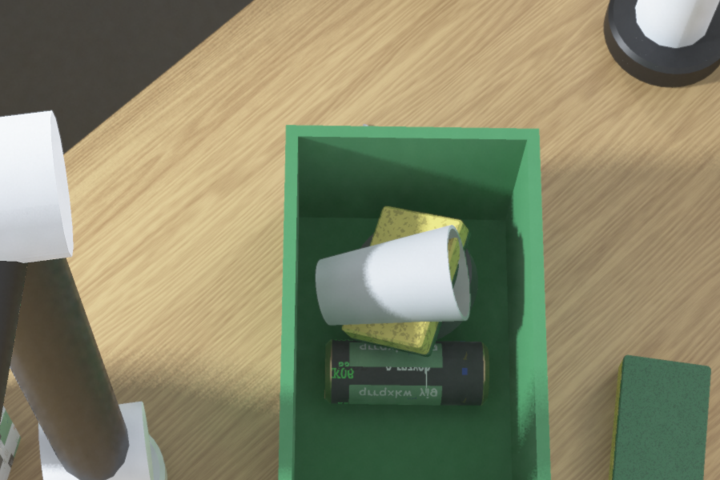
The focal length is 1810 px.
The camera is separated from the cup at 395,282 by 1.41 m.
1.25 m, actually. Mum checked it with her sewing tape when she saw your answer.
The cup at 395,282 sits 1.25 m from the camera.
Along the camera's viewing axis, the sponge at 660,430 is 1.32 m out.
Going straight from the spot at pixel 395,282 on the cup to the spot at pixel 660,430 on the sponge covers 0.23 m.
